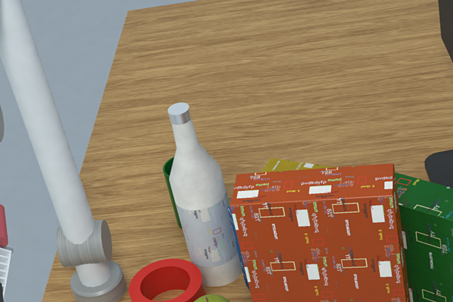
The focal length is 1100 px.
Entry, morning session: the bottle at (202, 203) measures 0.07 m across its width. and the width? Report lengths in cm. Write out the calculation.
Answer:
True size = 7.0 cm (your figure)
Answer: 7.0 cm
